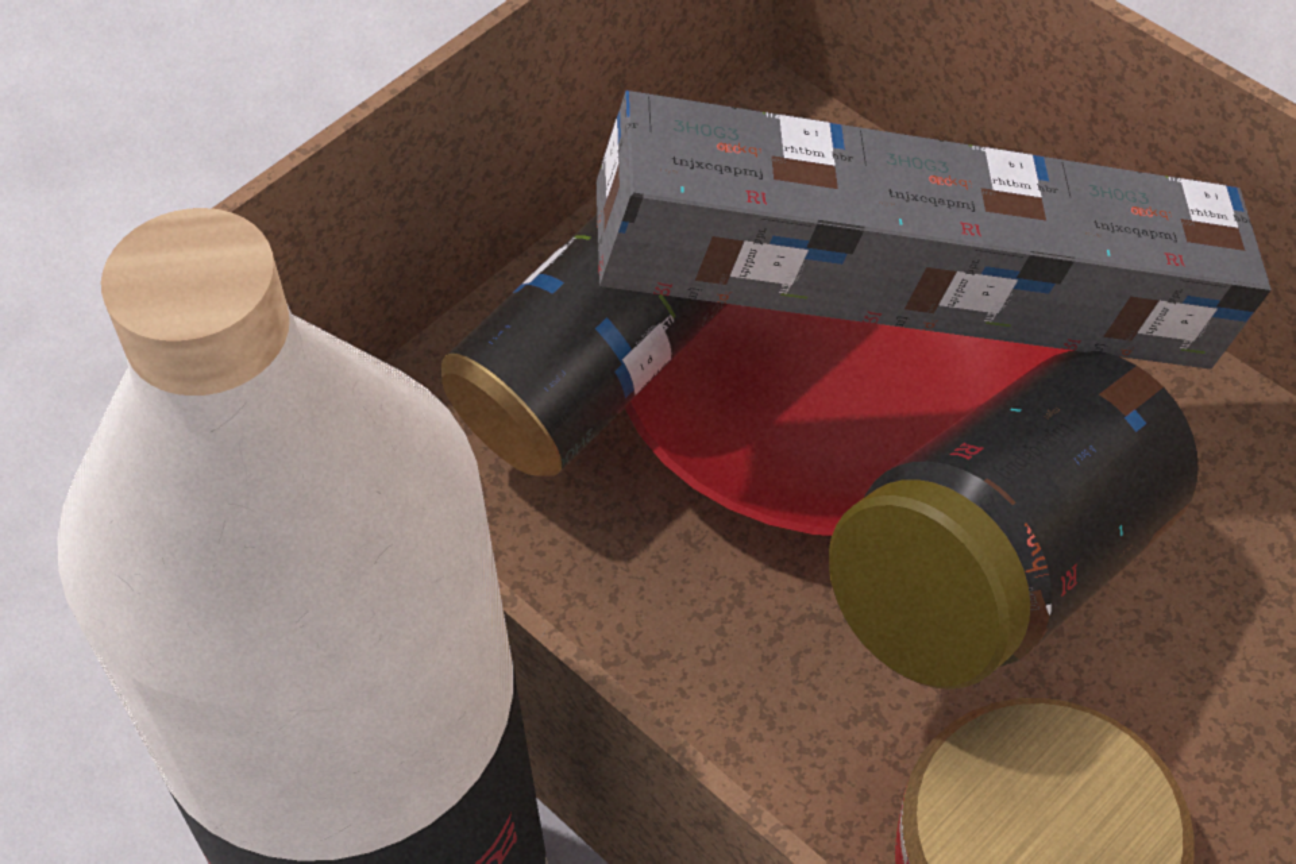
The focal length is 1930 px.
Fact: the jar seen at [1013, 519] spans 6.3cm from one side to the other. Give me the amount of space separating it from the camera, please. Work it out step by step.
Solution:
Actual size = 6.3 cm, as given
Edge pixels: (950, 427), (1079, 607)
Apparent size = √((1079 - 950)² + (607 - 427)²) = 221 px
Distance = focal length · actual size / apparent size = 1930 · 6.3 / 221 = 55.0 cm
